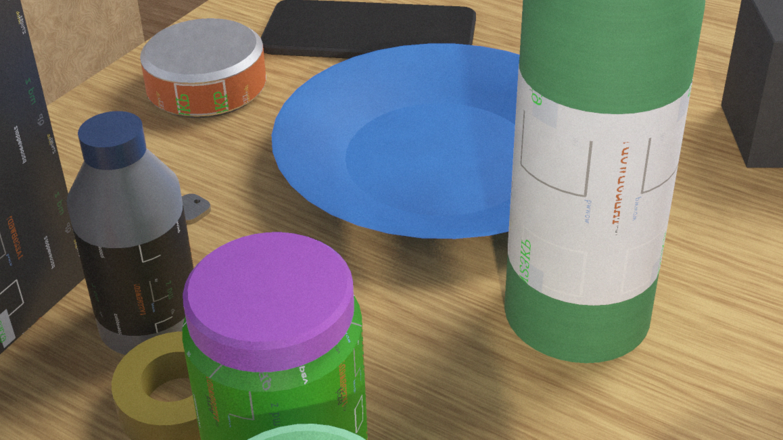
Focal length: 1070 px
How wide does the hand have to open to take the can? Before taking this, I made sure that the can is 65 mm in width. 65 mm, as you mentioned.
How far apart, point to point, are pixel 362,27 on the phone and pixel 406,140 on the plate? Straight line: 115 mm.
